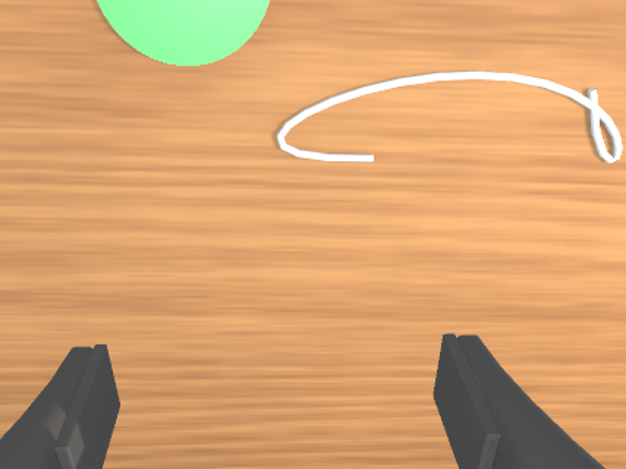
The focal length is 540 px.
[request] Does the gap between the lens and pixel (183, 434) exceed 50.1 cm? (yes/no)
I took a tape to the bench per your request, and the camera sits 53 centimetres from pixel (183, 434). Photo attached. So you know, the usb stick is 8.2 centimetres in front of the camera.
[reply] Yes
